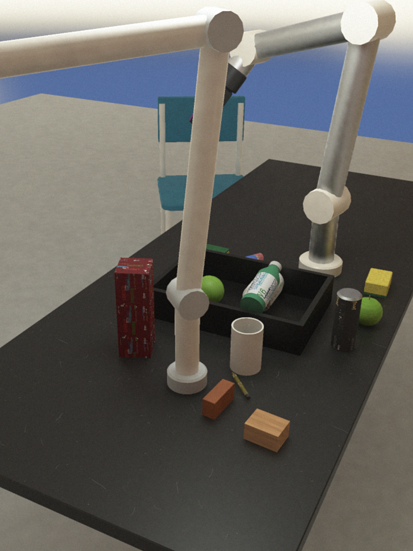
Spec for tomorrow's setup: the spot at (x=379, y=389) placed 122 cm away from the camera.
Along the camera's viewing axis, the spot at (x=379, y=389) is 244.5 cm out.
